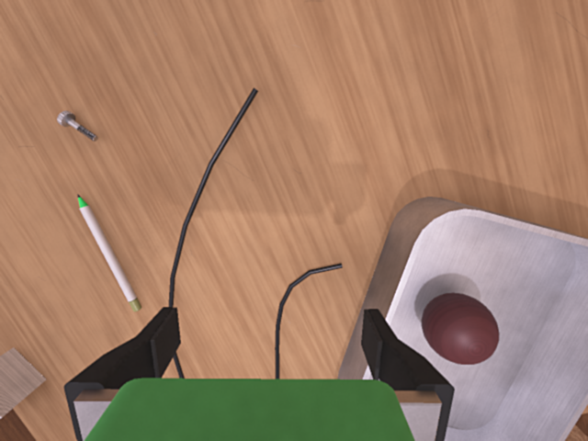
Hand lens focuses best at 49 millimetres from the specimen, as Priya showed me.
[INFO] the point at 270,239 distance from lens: 277 millimetres
